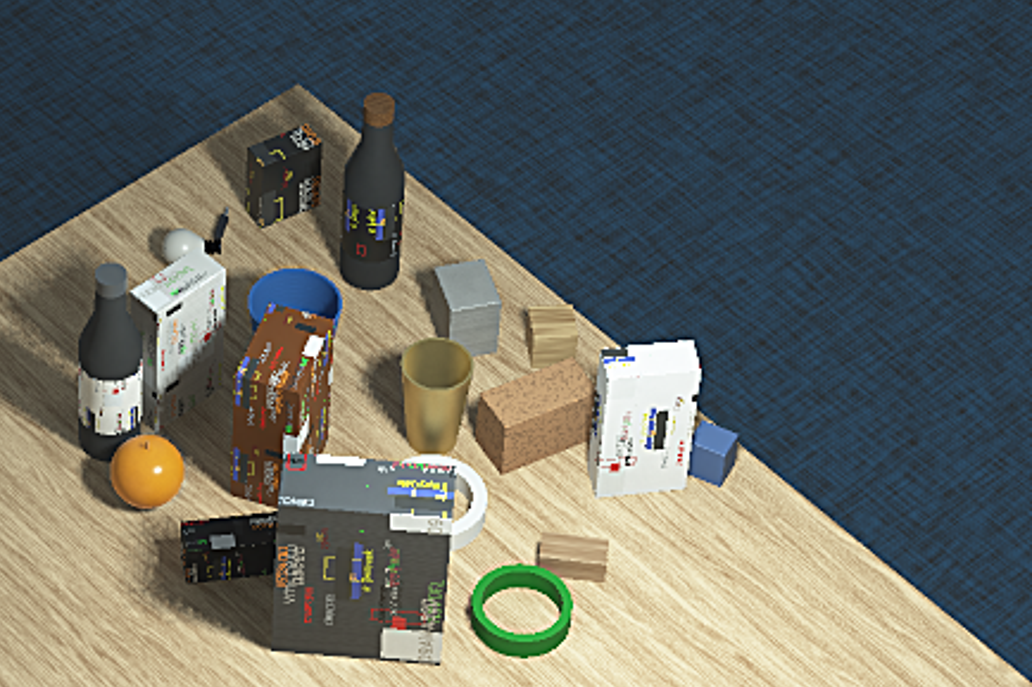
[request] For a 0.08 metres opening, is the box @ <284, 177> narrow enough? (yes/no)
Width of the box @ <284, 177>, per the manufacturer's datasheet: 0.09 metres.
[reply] No
